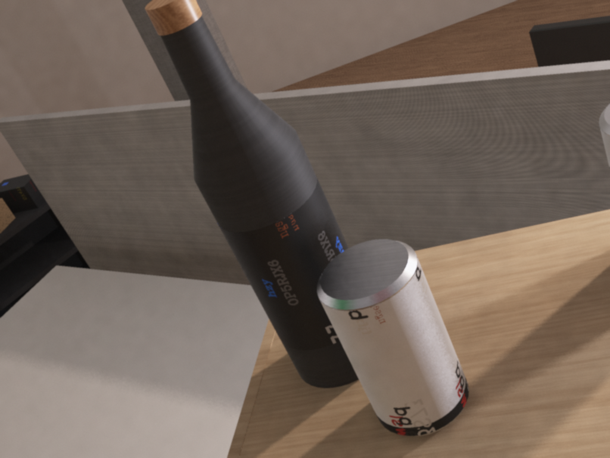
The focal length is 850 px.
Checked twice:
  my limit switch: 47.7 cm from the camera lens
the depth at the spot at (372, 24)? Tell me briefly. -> The range from the camera to the spot at (372, 24) is 394.4 cm.
